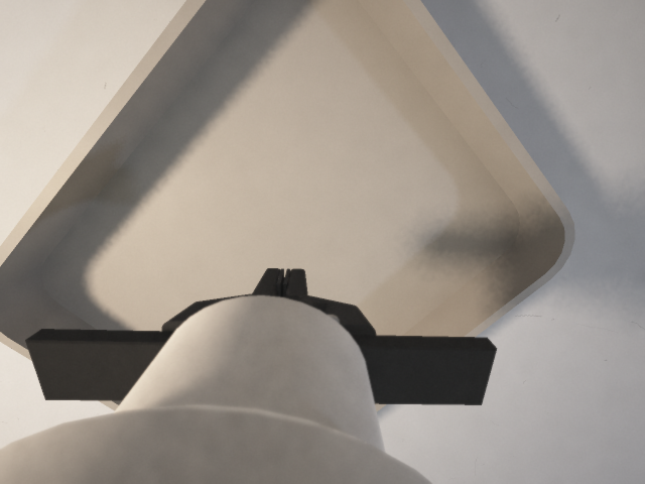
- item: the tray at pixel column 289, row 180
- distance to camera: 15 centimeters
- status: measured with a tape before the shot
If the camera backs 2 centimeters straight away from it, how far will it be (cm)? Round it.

17 centimeters

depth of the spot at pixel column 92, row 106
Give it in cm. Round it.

Roughly 14 centimeters

